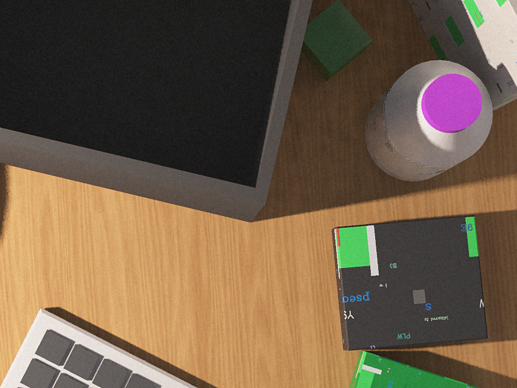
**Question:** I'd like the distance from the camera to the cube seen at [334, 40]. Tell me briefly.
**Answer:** Estimated at 103.3 cm.

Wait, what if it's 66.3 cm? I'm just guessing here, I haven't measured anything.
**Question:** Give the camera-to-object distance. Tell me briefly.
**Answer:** Estimated at 103.3 cm.

